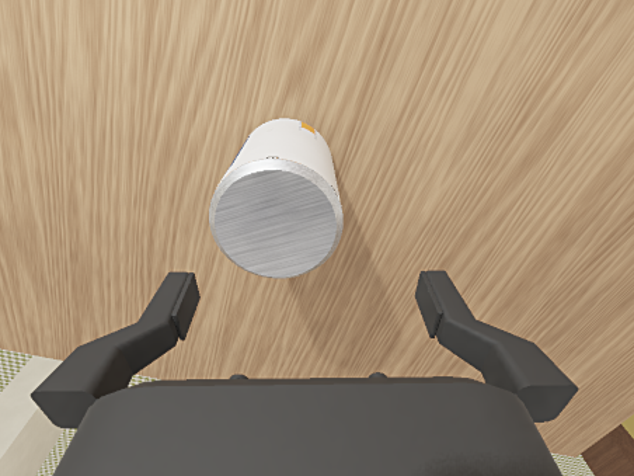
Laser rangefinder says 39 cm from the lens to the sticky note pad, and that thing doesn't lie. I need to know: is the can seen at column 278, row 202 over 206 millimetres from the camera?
no
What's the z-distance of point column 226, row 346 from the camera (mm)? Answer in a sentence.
The scene depth at point column 226, row 346 is 383 millimetres.
